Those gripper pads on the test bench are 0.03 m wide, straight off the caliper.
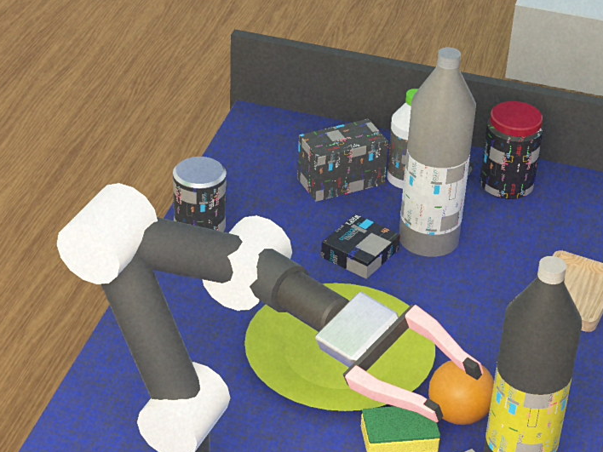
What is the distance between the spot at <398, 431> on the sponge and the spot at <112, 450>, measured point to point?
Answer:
~0.35 m
